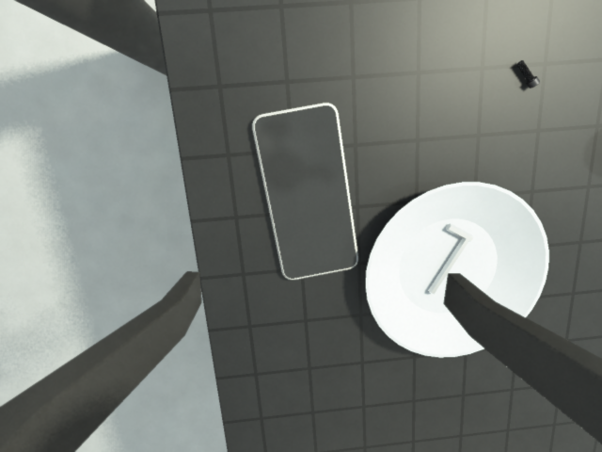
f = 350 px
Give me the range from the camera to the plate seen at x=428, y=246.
approximately 35.1 centimetres
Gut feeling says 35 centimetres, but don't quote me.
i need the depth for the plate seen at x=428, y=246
approximately 35.1 centimetres
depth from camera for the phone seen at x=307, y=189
approximately 32.4 centimetres
